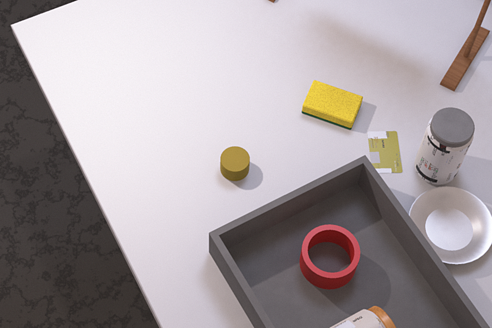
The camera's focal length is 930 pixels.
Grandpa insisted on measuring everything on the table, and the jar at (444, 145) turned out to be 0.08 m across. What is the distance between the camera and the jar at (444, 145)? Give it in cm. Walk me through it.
Real size = 8.0 cm (from the question)
Opposite edges: (422, 137), (465, 154)
Size in the image = √((465 - 422)² + (154 - 137)²) = 46 px
Depth = focal length · real size / size in the image = 930 · 8.0 / 46 = 161.7 cm
